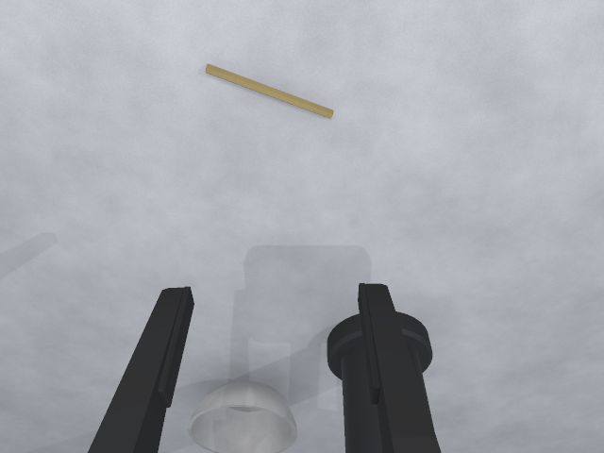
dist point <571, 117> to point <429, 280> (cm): 15
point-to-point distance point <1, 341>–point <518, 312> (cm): 45
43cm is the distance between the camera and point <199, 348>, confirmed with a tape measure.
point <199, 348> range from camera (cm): 43
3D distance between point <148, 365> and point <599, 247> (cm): 34
